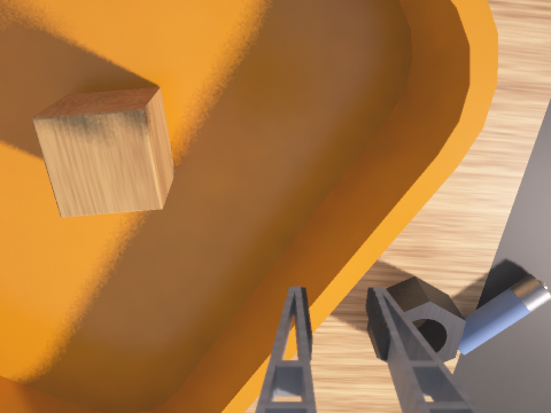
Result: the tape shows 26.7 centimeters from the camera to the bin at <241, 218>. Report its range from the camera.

26.7 centimeters

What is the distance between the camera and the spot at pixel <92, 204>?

20.7 centimeters

